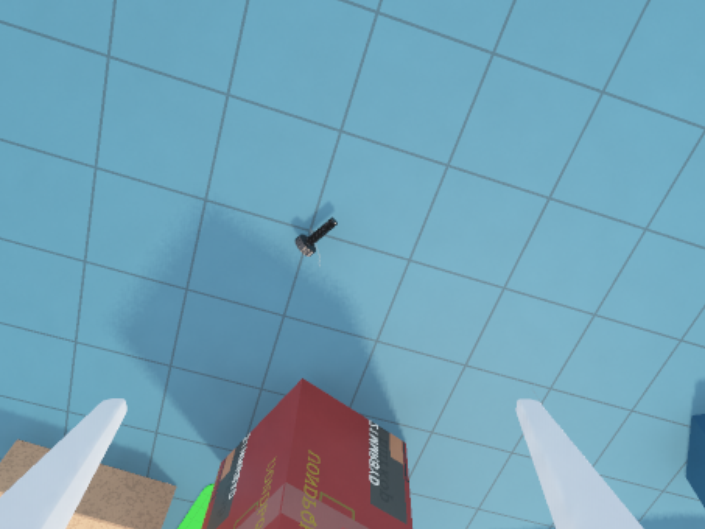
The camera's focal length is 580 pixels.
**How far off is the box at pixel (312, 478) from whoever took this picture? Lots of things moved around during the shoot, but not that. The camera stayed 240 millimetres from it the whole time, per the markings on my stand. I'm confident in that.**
According to the information above, 240 millimetres.

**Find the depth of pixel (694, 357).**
The depth is 276 millimetres.

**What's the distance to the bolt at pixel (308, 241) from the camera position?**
246 millimetres from the camera.

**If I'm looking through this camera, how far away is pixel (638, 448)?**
The camera is 304 millimetres from pixel (638, 448).

